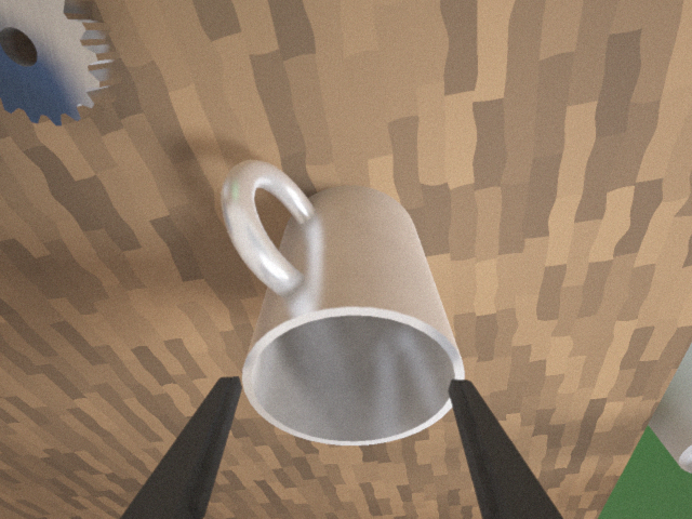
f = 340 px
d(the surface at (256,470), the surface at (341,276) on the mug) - 31.4 centimetres
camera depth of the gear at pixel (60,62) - 12.2 centimetres
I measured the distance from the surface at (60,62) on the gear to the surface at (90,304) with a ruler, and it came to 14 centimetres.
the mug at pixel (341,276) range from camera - 10.3 centimetres
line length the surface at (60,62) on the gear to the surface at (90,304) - 14 centimetres
